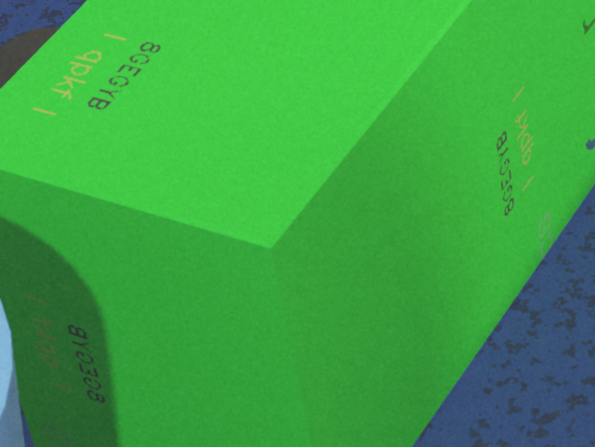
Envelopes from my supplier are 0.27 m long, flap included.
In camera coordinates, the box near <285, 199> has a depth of 0.381 m.
